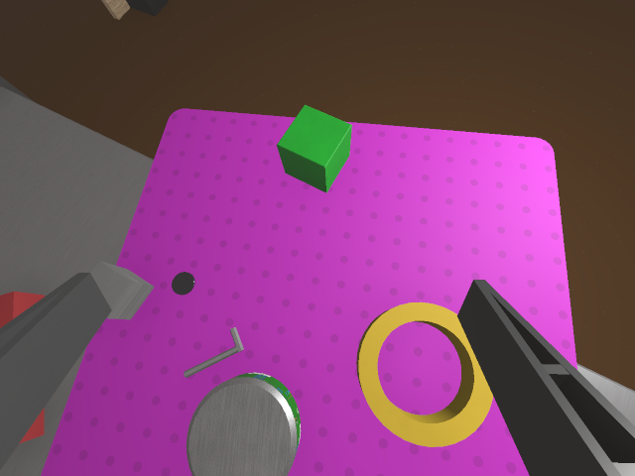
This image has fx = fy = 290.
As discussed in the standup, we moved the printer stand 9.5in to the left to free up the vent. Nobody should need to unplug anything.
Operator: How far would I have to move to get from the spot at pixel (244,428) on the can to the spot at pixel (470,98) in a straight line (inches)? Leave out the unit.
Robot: 64
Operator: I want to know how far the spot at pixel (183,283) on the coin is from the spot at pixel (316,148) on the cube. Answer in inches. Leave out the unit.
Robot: 7.3
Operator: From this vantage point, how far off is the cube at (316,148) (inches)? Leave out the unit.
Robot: 10.6
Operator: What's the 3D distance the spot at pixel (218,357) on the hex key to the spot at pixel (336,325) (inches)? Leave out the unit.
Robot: 4.4
